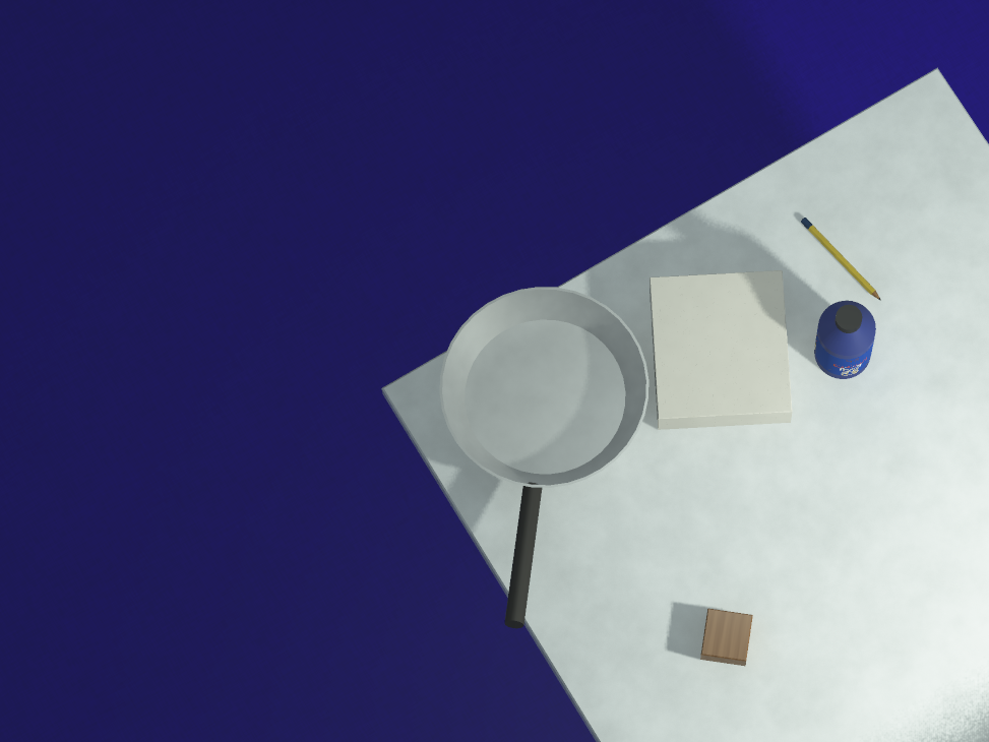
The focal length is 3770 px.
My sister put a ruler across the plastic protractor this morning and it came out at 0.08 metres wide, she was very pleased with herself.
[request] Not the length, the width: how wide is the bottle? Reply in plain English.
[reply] That'd be about 0.06 metres.
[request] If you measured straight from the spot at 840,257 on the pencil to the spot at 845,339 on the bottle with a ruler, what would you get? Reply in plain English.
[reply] That's roughly 0.17 metres.
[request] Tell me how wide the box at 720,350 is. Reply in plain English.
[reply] Maybe 0.15 metres.
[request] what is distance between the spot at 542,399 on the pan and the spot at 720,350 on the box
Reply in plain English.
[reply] My estimate is 0.21 metres.
